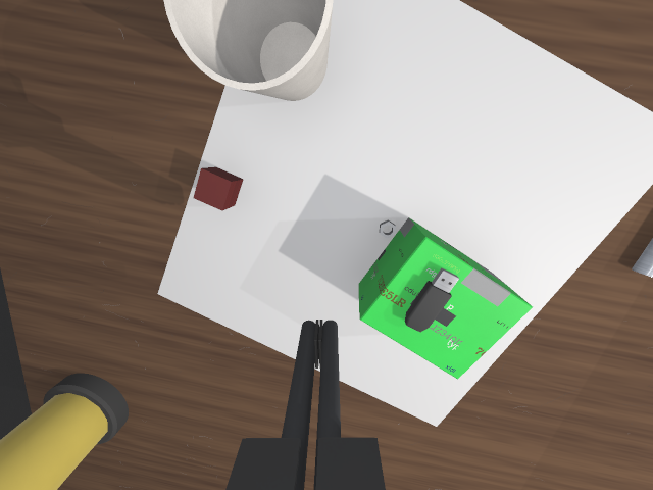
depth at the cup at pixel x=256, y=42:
0.197 m
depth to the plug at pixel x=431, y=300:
0.183 m
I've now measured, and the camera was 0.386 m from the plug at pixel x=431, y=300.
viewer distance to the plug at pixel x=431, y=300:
0.386 m
